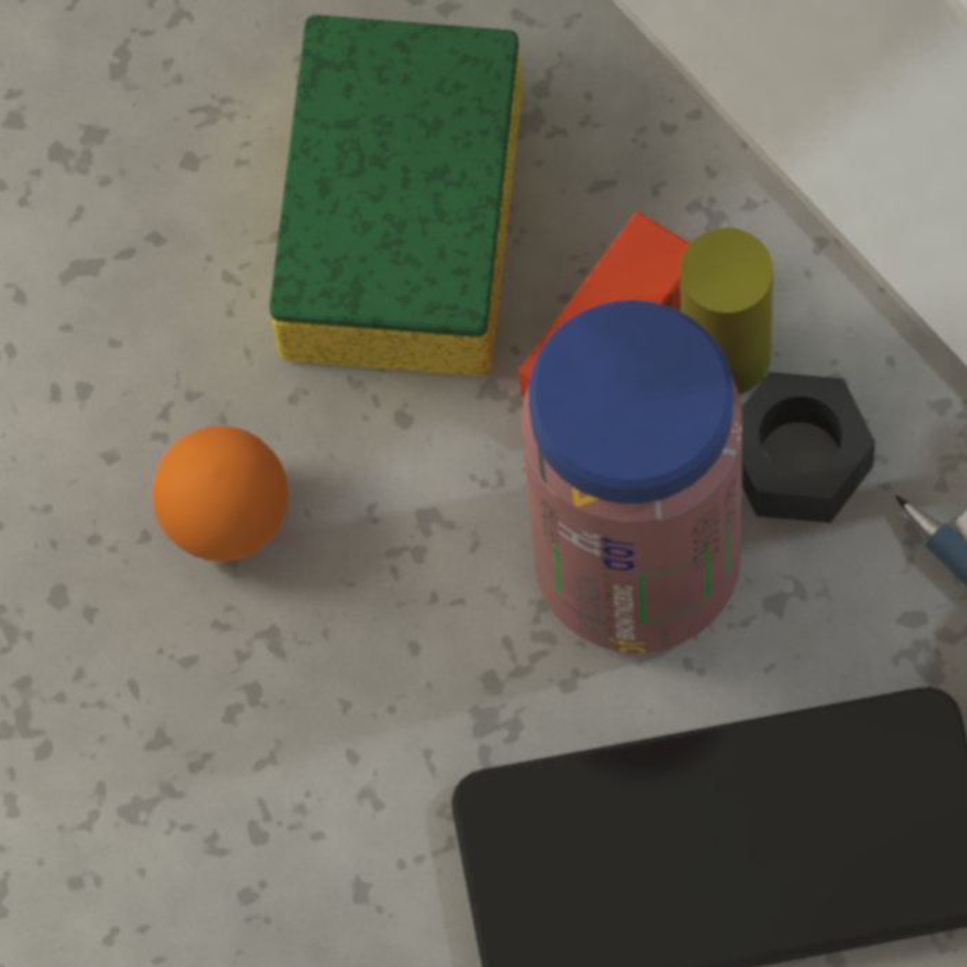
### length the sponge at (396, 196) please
0.3 feet

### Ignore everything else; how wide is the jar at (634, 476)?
0.2 feet

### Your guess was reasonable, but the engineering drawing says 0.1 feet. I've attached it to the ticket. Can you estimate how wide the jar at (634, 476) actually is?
0.1 feet

